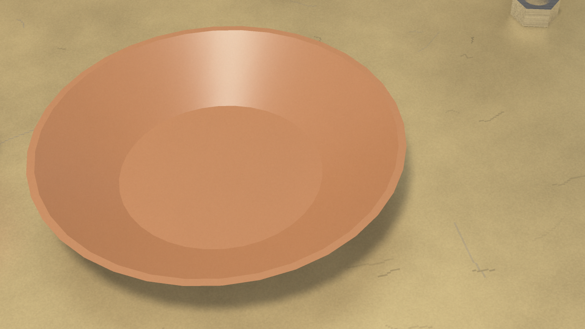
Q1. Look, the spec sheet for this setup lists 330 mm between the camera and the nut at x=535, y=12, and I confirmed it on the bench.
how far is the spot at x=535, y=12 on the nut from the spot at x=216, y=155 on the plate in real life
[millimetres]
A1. approx. 127 mm

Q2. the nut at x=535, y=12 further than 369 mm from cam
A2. no

